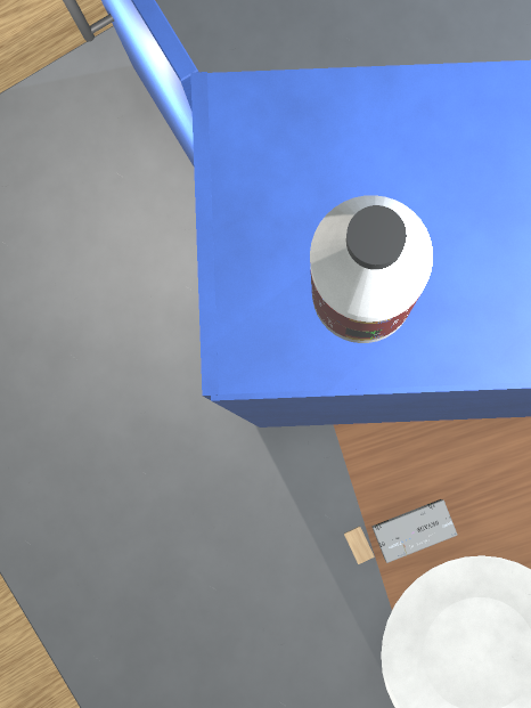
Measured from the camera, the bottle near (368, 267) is 51.2 cm away.
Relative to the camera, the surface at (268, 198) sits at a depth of 68.6 cm.
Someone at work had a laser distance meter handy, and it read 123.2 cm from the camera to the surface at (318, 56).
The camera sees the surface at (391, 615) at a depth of 114 cm.
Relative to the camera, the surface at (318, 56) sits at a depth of 123.2 cm.
